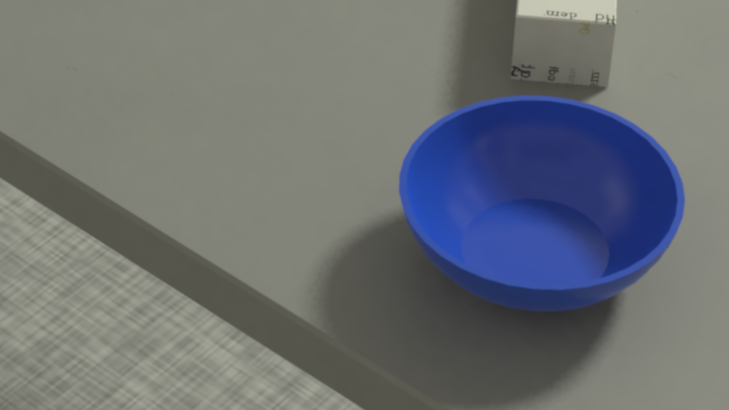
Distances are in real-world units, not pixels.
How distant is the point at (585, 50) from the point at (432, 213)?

I'd say 12.5 cm.

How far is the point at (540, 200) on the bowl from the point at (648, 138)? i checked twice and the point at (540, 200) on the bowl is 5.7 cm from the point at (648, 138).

It comes to 5.7 cm.

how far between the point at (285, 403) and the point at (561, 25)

98.9 cm

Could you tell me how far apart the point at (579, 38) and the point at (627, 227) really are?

I get 11.1 cm.

